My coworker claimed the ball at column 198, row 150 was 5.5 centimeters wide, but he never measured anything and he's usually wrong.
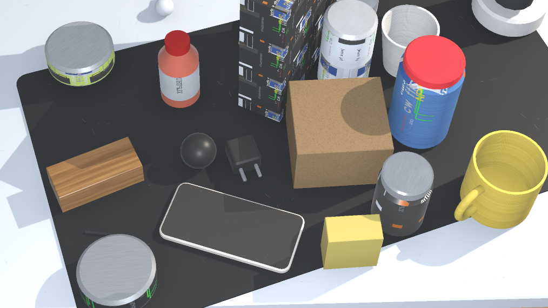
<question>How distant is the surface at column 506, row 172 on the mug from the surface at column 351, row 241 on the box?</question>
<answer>roughly 24.9 centimeters</answer>
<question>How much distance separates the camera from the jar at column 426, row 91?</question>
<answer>roughly 113.4 centimeters</answer>
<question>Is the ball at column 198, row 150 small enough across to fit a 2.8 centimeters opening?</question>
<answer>nope</answer>
